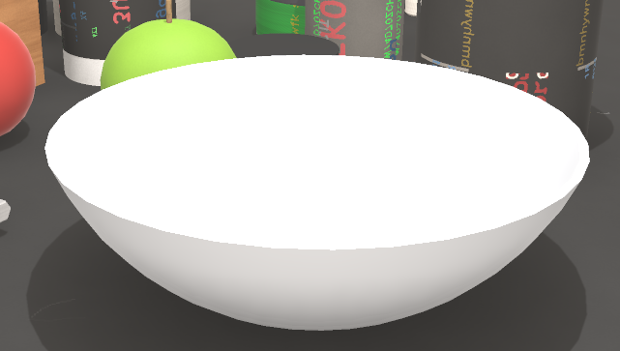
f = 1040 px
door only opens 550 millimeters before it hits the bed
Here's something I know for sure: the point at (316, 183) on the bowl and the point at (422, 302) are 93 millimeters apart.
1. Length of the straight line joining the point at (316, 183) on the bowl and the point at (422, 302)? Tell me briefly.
The point at (316, 183) on the bowl and the point at (422, 302) are 93 millimeters apart.
